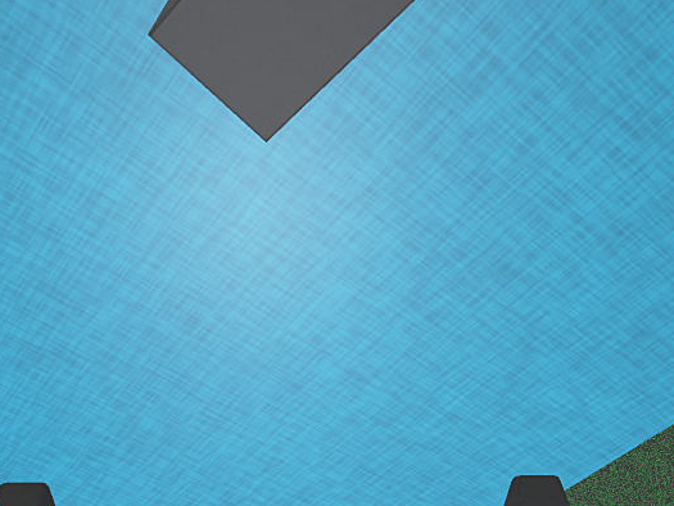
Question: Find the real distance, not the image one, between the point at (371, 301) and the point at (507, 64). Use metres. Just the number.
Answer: 0.126

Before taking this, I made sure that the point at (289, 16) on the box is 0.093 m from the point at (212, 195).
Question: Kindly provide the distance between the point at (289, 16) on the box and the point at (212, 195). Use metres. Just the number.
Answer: 0.093

